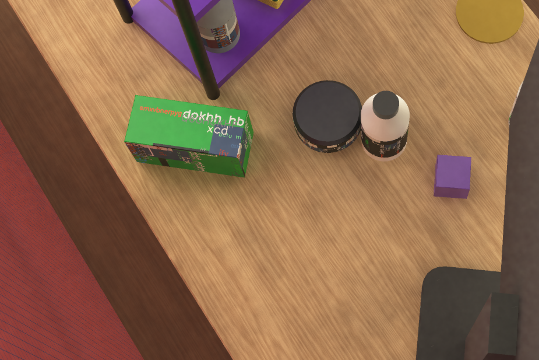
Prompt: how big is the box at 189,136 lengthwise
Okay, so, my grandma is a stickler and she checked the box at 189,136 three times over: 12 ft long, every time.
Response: That 12 ft doesn't fit this picture. I'd estimate 0.5 ft.

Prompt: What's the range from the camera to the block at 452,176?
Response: 4.2 ft, roughly.

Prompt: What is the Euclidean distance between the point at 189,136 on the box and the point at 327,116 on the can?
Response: Around 0.6 ft, point to point.

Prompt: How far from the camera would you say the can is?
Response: Around 4.3 ft.

